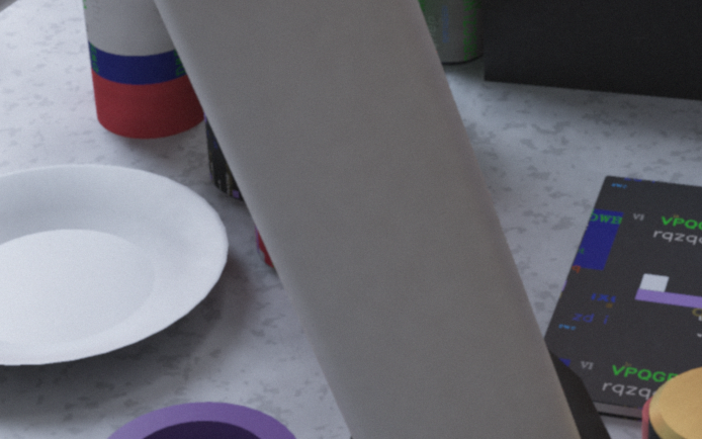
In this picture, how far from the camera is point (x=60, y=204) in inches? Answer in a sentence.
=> It's 50.6 inches away.
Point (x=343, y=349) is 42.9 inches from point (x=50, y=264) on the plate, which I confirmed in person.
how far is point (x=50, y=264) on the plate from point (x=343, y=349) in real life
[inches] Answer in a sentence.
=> I get 42.9 inches.
